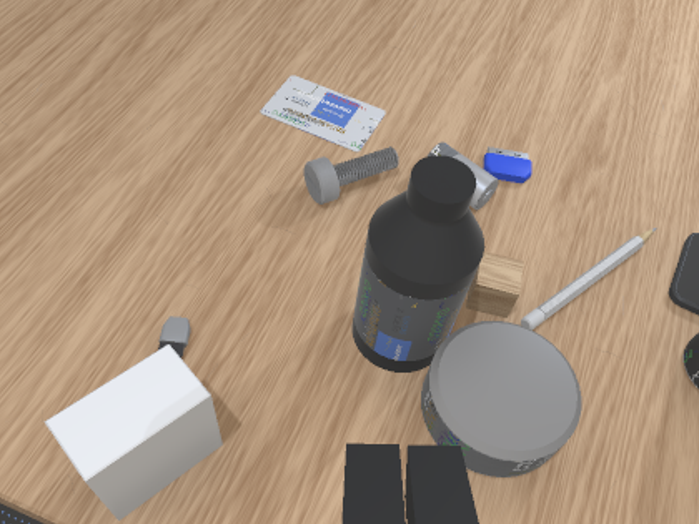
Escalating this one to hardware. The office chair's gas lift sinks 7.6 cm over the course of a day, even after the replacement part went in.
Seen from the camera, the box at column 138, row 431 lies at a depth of 27.4 cm.
